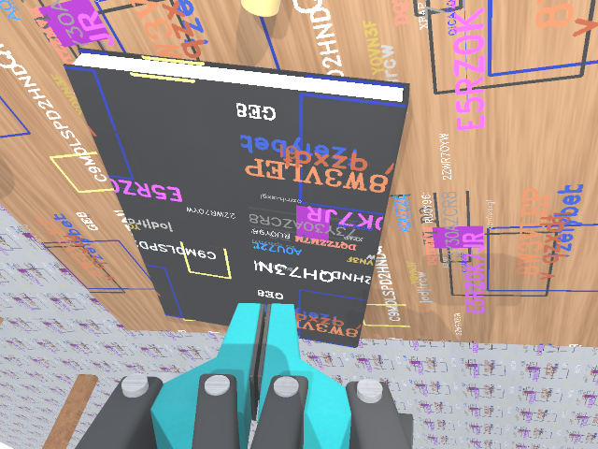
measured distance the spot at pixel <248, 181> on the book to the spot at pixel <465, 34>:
120 millimeters
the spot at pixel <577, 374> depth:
1860 millimeters
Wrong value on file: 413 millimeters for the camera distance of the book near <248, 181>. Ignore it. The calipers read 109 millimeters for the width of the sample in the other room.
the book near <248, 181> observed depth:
250 millimeters
